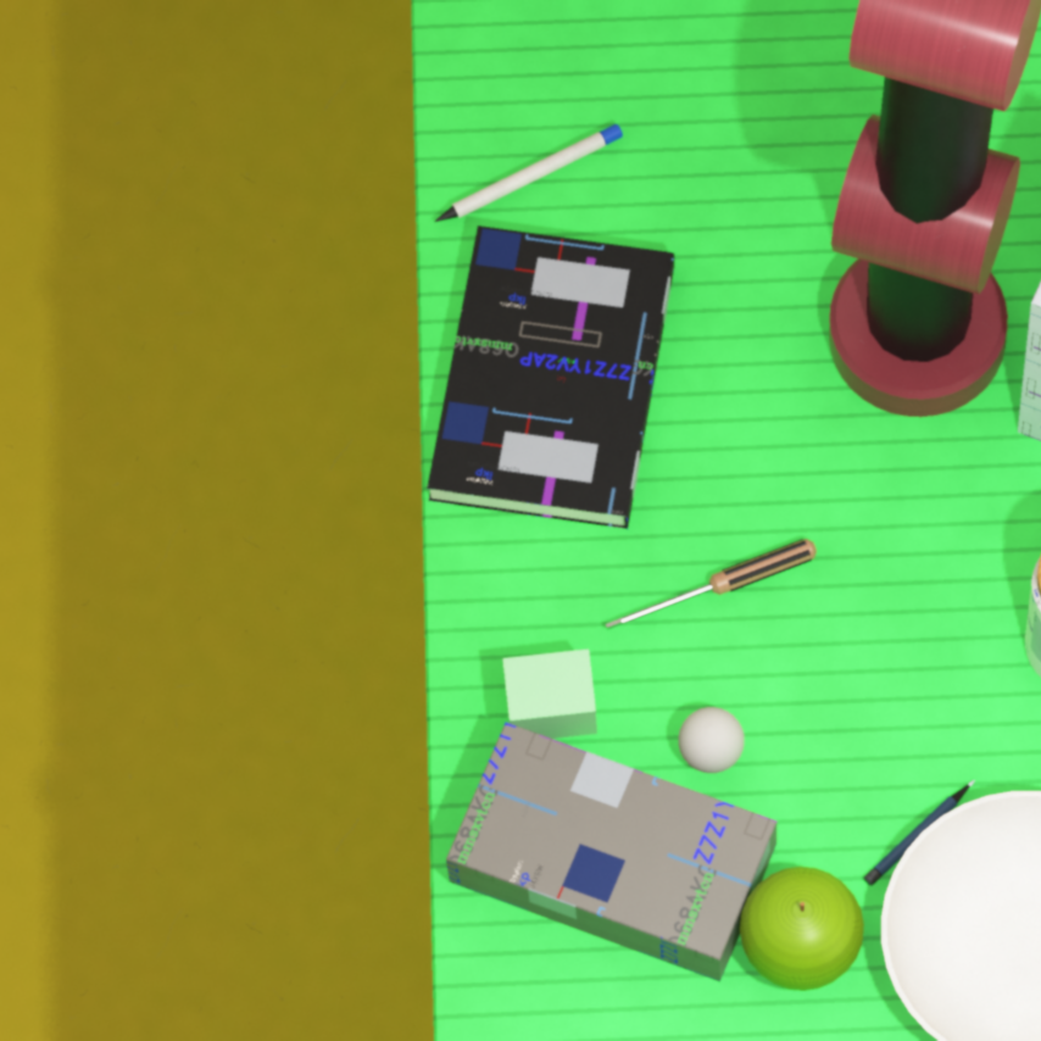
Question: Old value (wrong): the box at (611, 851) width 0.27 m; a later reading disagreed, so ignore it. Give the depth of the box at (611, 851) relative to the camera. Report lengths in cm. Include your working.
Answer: Actual size ≈ 10.0 cm
Opposite edges: (582, 930), (641, 771)
Apparent size = √((641 − 582)² + (930 − 771)²) = 170 px
Focal length ≈ 5500 px
Depth = focal length × actual size / apparent size = 5500 × 10.0 / 170 = 323.5 cm
